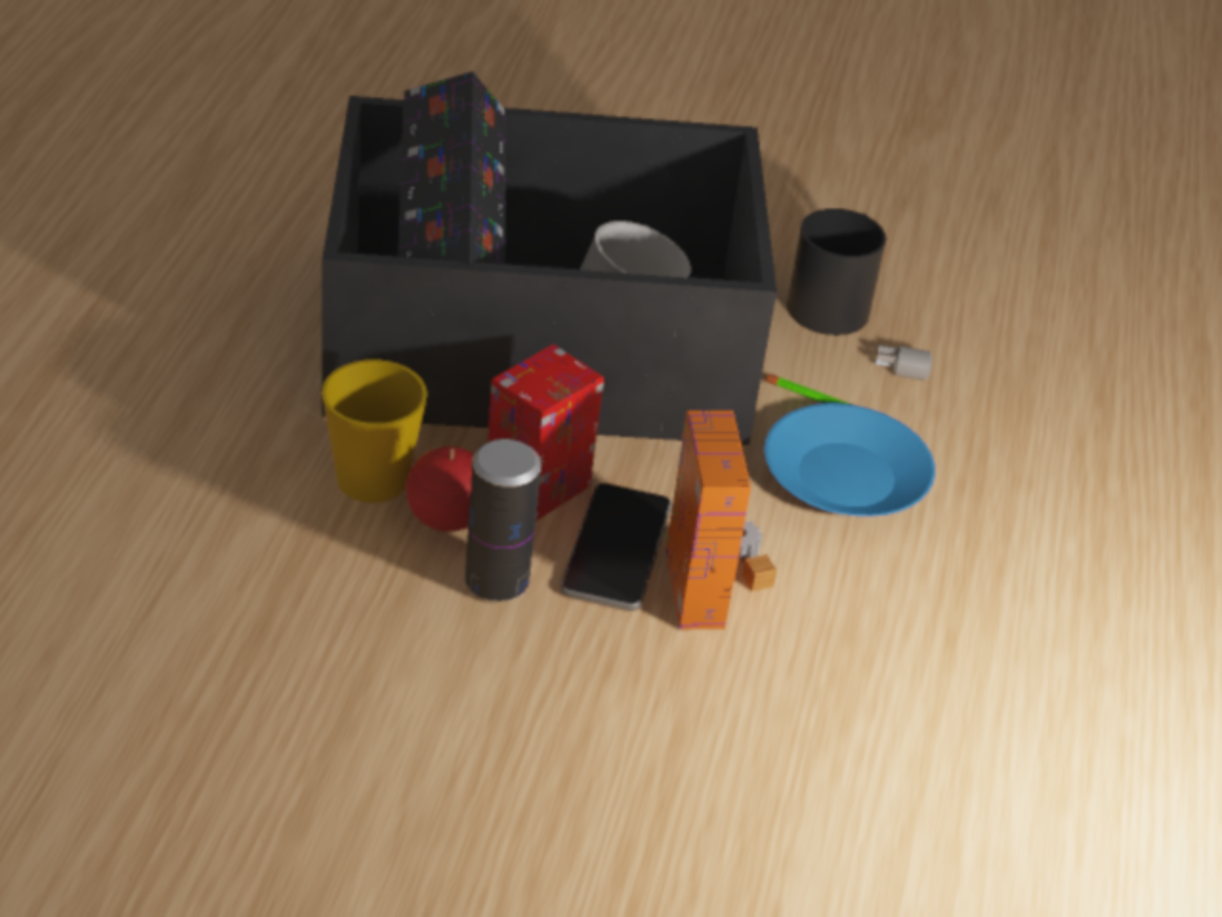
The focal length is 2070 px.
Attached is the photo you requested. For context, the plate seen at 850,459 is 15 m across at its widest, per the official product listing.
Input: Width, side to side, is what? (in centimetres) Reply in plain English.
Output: 15 m can't be right. It looks like about 15 centimetres.
